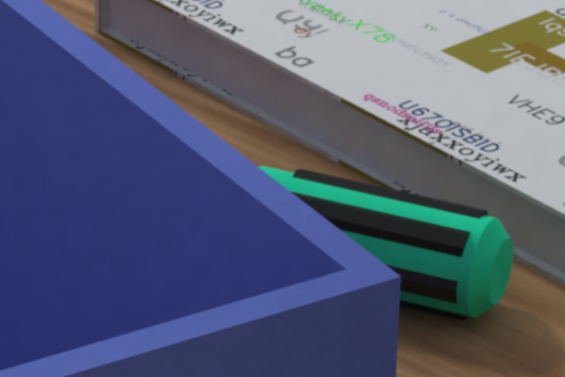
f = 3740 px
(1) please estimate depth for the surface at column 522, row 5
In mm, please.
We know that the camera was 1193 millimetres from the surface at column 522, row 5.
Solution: 1193 millimetres
